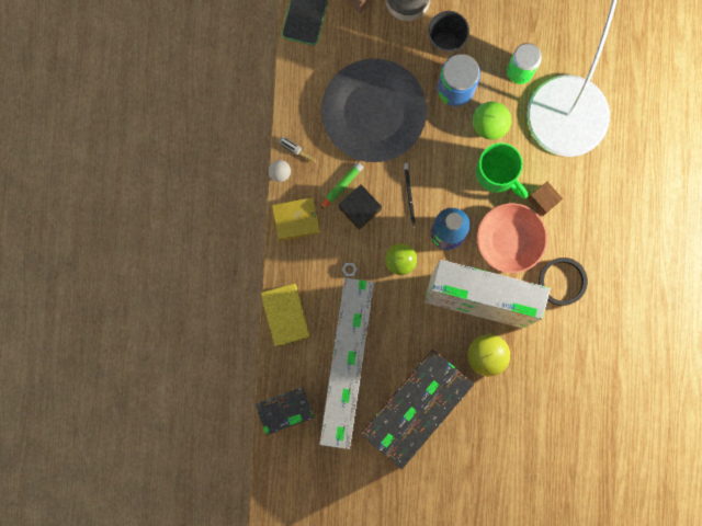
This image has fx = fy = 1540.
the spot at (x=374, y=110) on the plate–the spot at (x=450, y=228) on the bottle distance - 0.35 metres.
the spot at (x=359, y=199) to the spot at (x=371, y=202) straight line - 0.02 metres.
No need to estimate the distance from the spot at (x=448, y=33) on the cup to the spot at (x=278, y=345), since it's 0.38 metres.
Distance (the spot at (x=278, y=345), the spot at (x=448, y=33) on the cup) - 0.38 metres.
